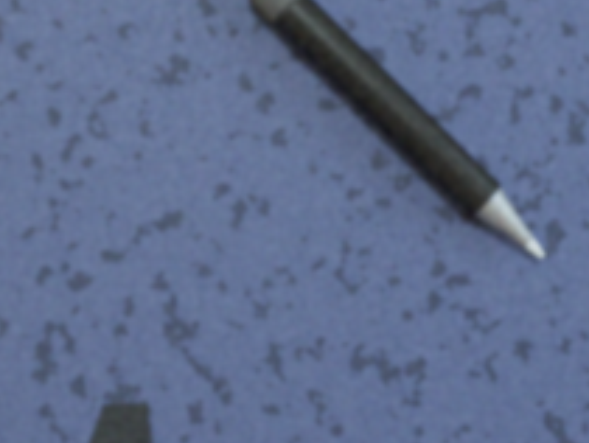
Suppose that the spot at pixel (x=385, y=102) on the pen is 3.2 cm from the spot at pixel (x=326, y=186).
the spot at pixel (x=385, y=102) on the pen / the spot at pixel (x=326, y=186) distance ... 3.2 cm.
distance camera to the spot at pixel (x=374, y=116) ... 31.1 cm.
